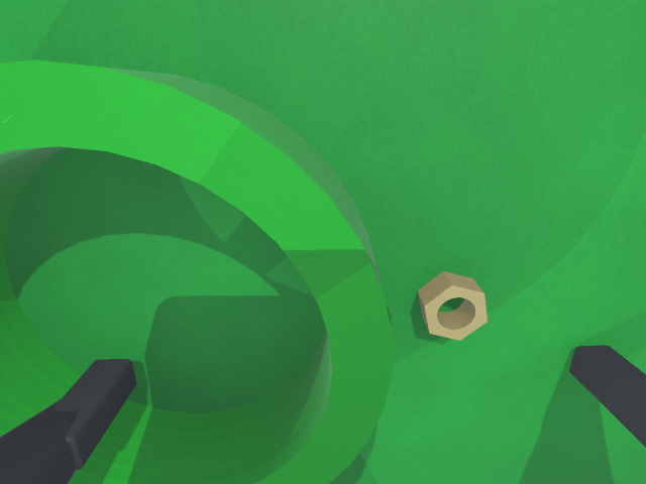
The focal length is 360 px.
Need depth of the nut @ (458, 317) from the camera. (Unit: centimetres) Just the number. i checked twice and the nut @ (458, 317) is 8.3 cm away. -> 8.3
